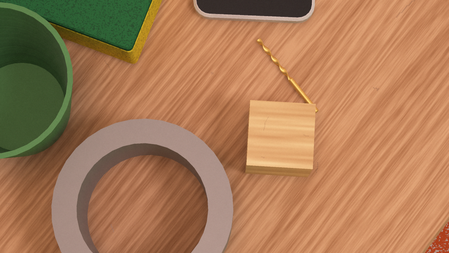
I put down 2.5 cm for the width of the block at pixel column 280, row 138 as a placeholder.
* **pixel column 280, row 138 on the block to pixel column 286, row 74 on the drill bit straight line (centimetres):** 6
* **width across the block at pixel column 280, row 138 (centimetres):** 3.9
